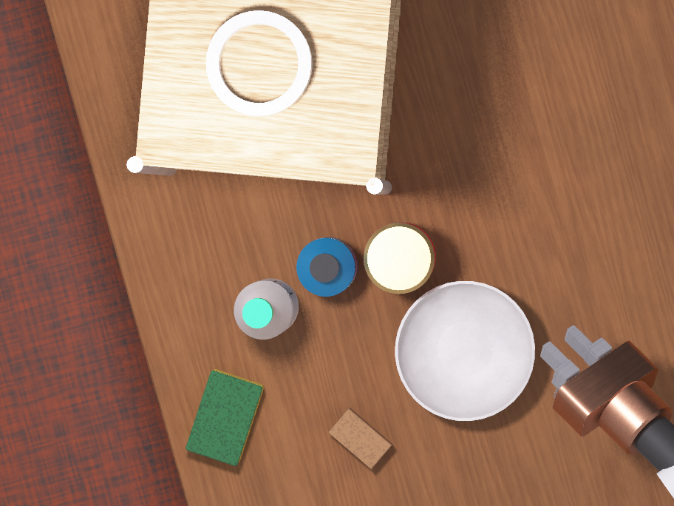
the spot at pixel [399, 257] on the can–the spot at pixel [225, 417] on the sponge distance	26 cm.
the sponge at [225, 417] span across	6 cm.
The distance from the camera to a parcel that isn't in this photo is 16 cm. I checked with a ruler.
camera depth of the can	356 cm.
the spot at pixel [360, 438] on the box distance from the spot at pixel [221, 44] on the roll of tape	56 cm.
